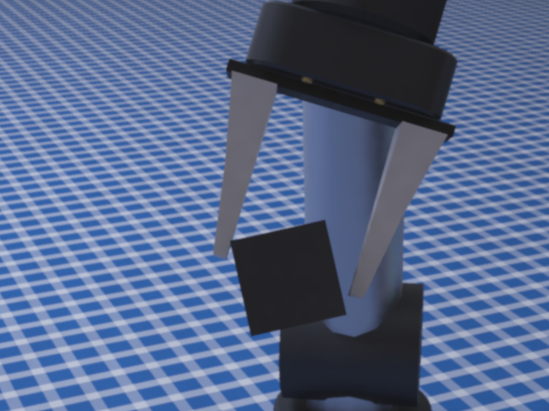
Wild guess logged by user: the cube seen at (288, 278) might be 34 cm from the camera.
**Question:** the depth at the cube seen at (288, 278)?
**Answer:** 53 cm

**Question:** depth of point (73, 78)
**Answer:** 218 cm

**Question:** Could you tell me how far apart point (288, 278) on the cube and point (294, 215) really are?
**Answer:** 99 cm

